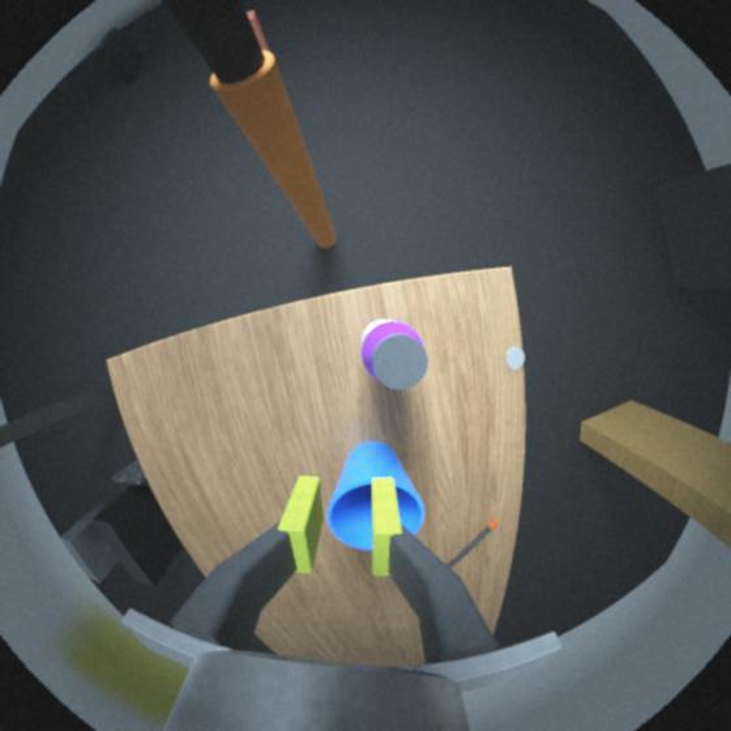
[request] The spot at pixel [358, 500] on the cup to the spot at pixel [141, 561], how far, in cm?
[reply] 188.4
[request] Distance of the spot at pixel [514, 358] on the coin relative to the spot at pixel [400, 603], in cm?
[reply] 42.8
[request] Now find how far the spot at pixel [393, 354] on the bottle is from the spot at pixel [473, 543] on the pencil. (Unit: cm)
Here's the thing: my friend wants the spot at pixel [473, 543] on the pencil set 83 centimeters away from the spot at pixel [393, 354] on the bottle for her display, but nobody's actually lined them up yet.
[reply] 33.4
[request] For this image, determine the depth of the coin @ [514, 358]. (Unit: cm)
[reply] 27.8
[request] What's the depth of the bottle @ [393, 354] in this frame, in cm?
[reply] 15
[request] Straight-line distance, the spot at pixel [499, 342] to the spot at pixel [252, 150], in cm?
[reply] 147.2
